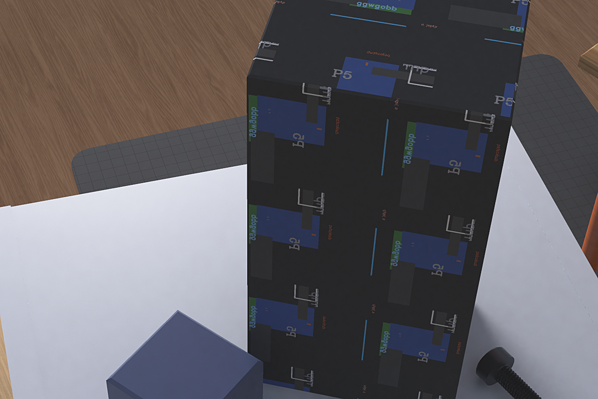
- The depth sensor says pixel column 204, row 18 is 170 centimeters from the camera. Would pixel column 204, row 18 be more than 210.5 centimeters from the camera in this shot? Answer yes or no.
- No.
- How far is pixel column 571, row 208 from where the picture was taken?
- 61 centimeters.
